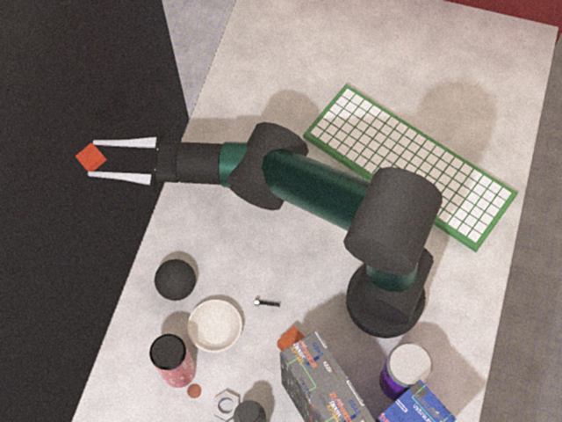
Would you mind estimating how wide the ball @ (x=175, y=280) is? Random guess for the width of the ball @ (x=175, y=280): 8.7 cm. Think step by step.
Distance from the camera ≈ 130.4 cm
Edges: (154, 280), (195, 280)
Span in pixels = 195 - 154 = 41 px
Focal length ≈ 830 px
True span = distance from the camera * span in pixels / focal length = 130.4 * 41 / 830 = 6.4 cm
